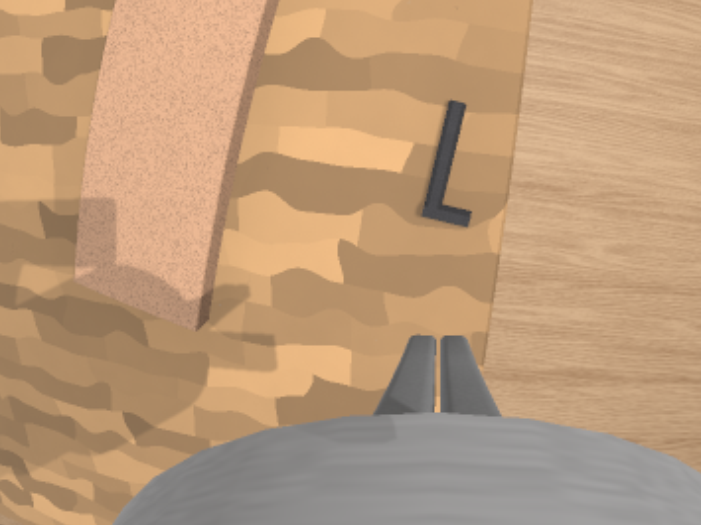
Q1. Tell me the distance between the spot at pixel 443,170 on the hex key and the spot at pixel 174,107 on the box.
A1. 15.4 cm

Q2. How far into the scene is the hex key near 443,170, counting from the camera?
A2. 29.9 cm

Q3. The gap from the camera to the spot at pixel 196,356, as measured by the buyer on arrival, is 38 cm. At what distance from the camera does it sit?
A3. 38 cm

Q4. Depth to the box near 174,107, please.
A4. 30.6 cm

